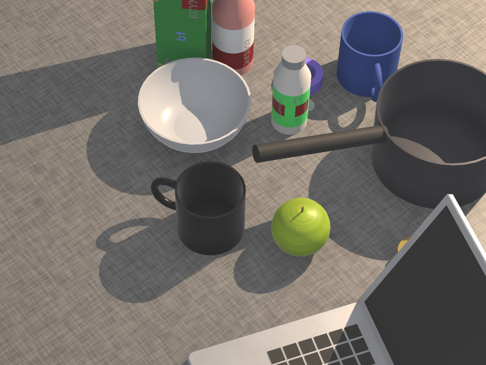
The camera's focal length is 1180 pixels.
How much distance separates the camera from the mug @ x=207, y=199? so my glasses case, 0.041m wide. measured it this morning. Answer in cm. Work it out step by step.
Physical span ≈ 9.0 cm
Opposite edges: (176, 220), (245, 195)
Span in the image = √((245 − 176)² + (220 − 195)²) = 73 px
Distance = focal length × physical span ÷ span in the image = 1180 × 9.0 ÷ 73 = 145.5 cm
